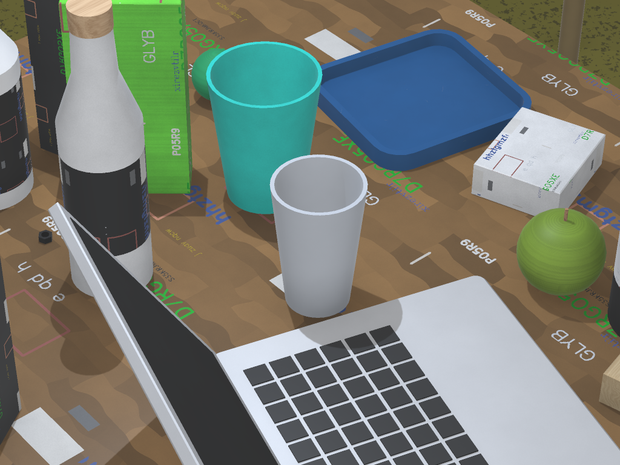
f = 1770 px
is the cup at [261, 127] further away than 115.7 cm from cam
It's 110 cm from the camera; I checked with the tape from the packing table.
No
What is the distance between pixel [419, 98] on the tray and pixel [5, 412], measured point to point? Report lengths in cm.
40.7 cm
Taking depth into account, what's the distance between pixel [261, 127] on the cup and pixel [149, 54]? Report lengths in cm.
8.3 cm
